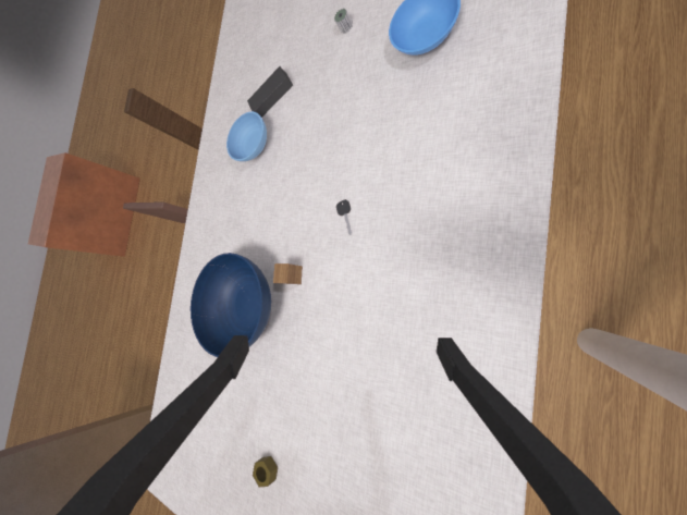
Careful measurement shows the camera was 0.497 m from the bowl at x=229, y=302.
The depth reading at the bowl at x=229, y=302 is 0.497 m.
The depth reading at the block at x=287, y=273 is 0.408 m.
